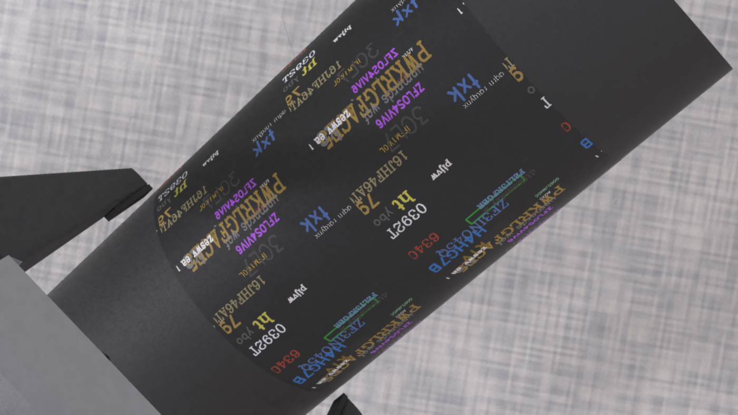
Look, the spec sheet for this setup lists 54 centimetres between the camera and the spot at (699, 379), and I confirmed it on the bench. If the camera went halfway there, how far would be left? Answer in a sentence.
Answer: That comes to 27 centimetres.
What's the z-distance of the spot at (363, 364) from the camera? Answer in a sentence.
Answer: Seen from the camera, the spot at (363, 364) lies at a depth of 34.7 centimetres.
